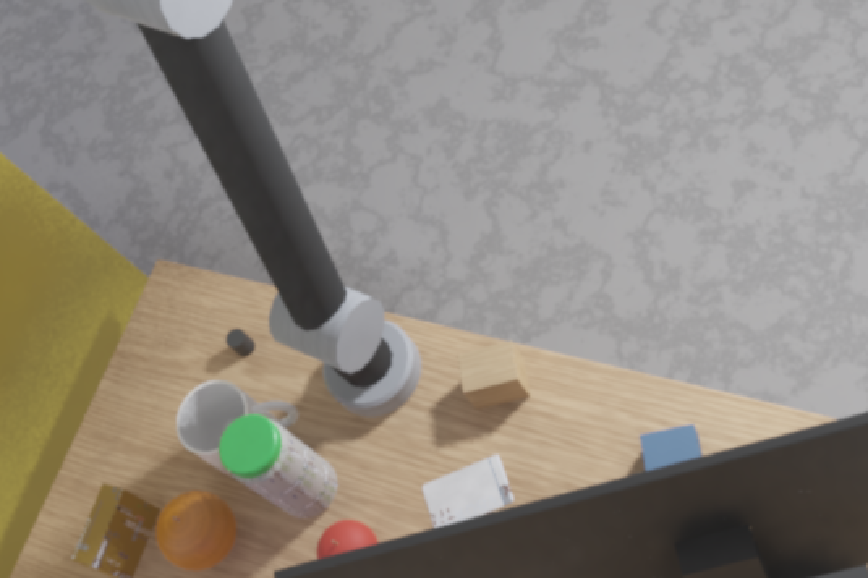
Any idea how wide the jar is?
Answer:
62 millimeters.
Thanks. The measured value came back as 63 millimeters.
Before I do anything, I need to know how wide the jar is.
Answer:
63 millimeters.
